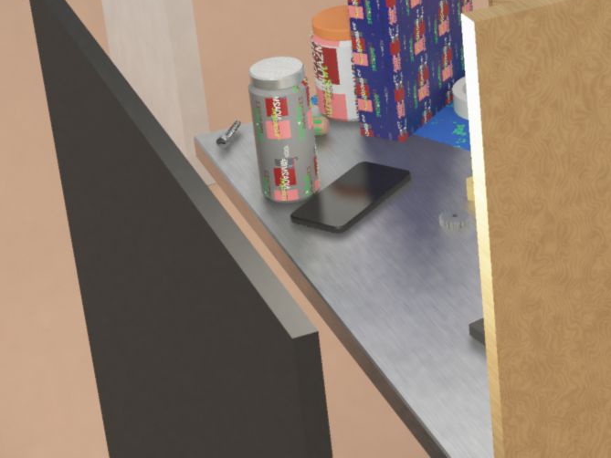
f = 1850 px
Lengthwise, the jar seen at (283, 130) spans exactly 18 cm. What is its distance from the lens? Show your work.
True size = 18.0 cm (given)
Edge pixels: (275, 58), (293, 202)
Size in the image = sqrt((293 - 275)**2 + (202 - 58)**2) = 145 px
Distance from the camera = focal length * true size / size in the image = 1850 * 18.0 / 145 = 229.7 cm
